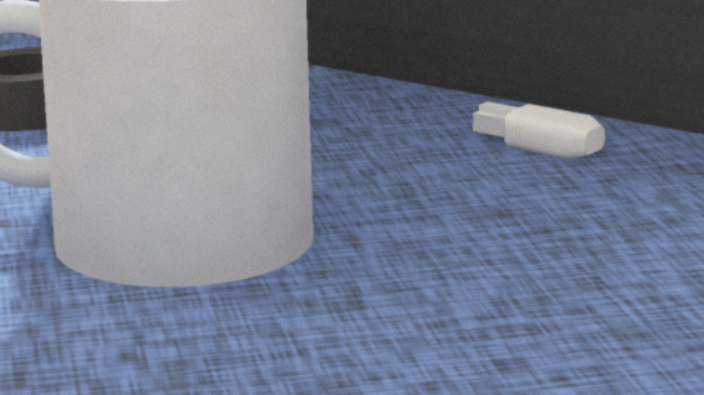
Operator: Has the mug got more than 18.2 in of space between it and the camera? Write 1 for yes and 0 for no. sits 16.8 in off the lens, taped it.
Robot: 0
